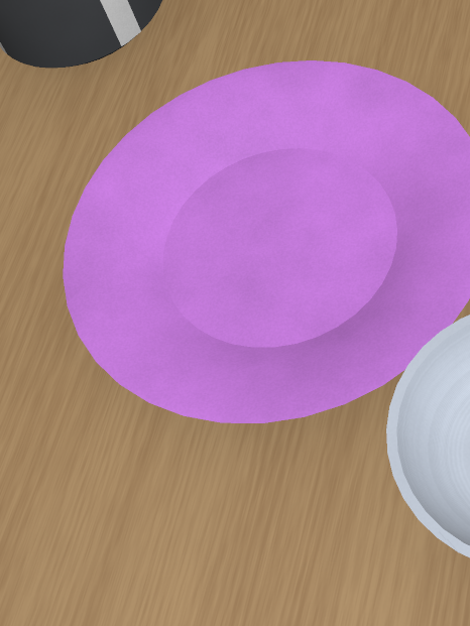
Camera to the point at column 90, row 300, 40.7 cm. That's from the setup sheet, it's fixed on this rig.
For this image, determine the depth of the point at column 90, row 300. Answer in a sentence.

Relative to the camera, the point at column 90, row 300 sits at a depth of 40.7 cm.

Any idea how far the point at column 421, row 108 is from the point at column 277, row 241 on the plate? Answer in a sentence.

Going straight from the point at column 277, row 241 on the plate to the point at column 421, row 108 covers 6.8 cm.

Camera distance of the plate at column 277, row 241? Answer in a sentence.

The distance from the camera to the plate at column 277, row 241 is 41.3 cm.

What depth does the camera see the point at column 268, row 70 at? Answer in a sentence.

The point at column 268, row 70 is at a depth of 44 cm.

